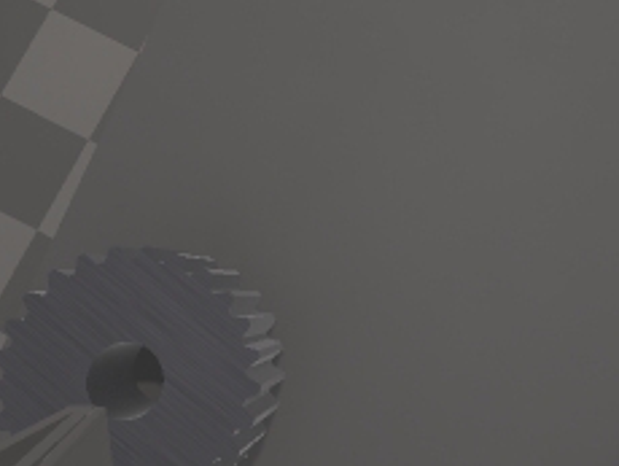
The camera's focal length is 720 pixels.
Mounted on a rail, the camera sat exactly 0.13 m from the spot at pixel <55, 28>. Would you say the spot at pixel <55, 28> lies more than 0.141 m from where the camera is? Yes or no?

No.

